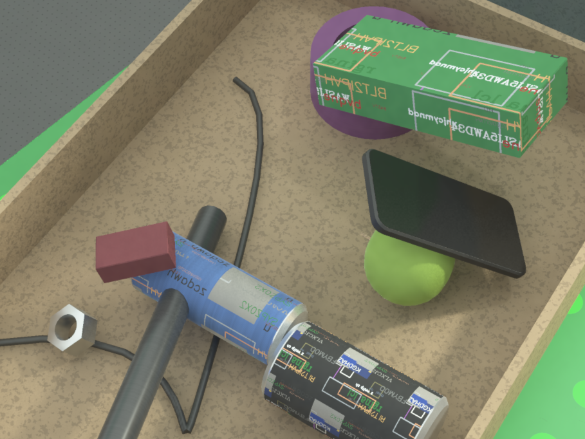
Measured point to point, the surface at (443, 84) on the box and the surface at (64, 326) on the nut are 34 cm apart.
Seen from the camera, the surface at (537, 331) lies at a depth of 86 cm.
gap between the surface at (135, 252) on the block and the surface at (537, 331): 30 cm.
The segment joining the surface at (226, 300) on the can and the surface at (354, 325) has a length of 11 cm.
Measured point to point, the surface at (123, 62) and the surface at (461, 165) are 130 cm apart.
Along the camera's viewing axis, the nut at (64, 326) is 94 cm out.
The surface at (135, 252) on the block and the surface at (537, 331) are 30 cm apart.
